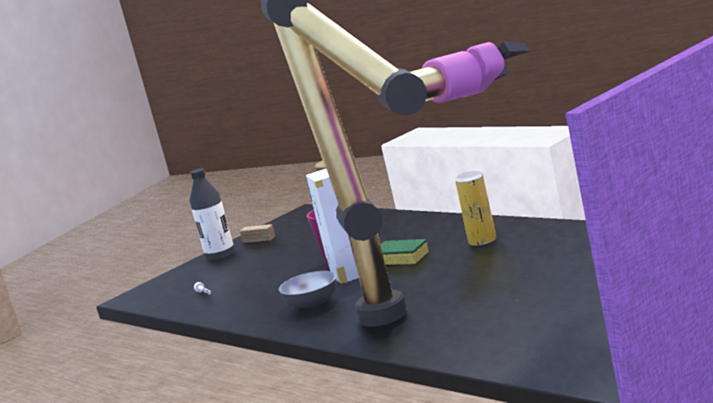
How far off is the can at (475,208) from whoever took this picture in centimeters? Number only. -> 213
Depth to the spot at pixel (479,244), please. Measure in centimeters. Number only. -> 215
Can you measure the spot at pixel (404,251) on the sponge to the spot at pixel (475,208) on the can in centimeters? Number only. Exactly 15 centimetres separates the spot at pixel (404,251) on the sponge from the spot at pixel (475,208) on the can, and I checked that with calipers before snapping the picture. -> 15
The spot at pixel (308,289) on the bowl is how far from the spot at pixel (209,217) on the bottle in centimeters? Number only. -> 41
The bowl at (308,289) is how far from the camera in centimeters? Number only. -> 207
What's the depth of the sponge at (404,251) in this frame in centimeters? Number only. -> 210
